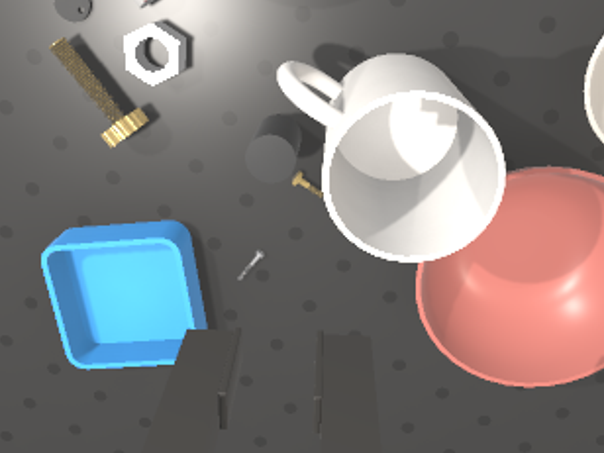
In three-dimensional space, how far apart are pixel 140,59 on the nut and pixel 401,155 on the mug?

Around 6.7 inches.

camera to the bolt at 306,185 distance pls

About 15.3 inches from the camera.

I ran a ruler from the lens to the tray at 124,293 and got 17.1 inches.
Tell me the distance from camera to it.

The camera is 17.1 inches from the tray at 124,293.

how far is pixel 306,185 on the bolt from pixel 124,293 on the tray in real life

It comes to 6.1 inches.

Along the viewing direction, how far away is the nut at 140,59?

14 inches from the camera.

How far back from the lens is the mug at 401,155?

The camera is 14.9 inches from the mug at 401,155.

